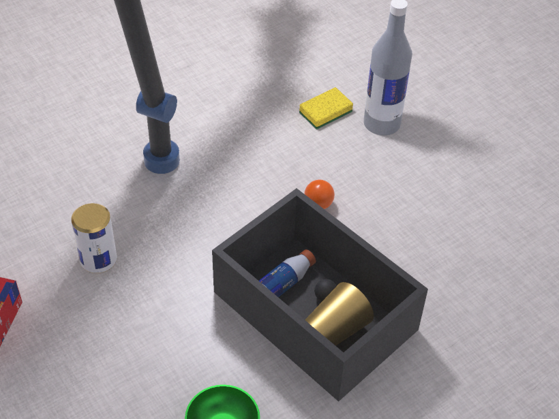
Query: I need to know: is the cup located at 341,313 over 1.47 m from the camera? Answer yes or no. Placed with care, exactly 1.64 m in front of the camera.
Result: Yes.
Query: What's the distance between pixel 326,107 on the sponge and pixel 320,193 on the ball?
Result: It comes to 0.26 m.
